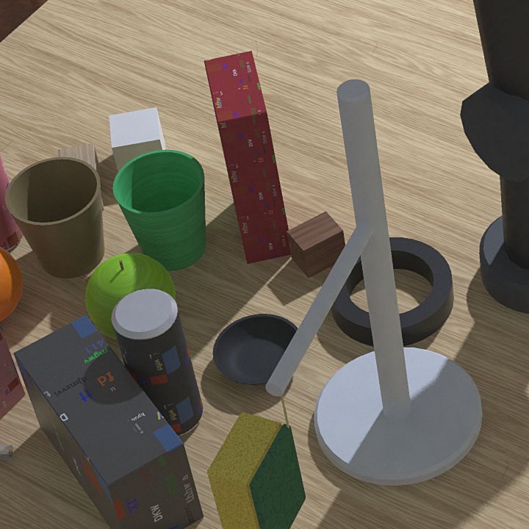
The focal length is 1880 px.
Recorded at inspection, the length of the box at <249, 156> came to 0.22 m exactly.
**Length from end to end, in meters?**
0.22 m

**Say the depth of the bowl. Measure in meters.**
1.87 m

